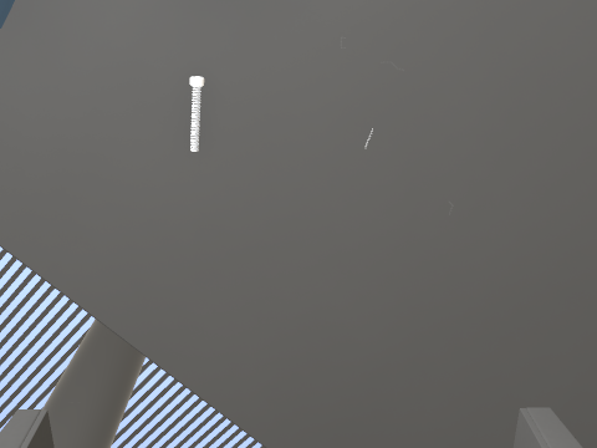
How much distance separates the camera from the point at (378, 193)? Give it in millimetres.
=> ~286 millimeters
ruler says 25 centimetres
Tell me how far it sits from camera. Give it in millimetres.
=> 250 millimeters
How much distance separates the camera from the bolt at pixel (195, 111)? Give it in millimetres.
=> ~233 millimeters
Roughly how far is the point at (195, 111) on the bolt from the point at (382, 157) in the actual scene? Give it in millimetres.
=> ~75 millimeters
